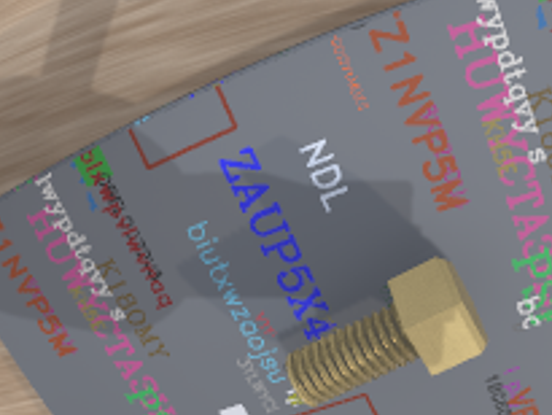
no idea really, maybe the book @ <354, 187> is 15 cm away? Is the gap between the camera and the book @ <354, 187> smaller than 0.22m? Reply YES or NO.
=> YES
